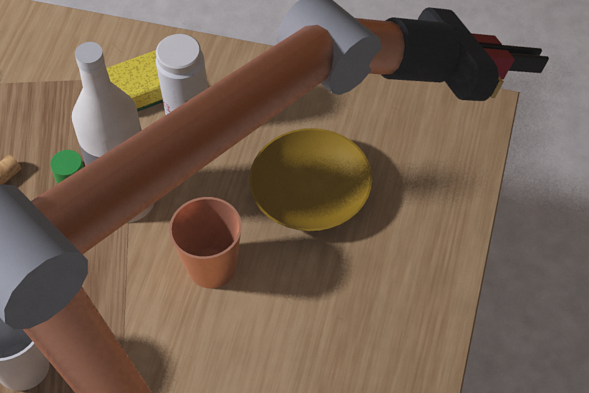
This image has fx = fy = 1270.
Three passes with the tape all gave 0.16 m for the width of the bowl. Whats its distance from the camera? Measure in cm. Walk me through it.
Real size ≈ 16.0 cm (your figure)
Endpoints: (249, 179), (372, 179)
Size in pixels = 372 - 249 = 123 px
Depth = focal length · real size / size in pixels = 1270 · 16.0 / 123 = 165.2 cm
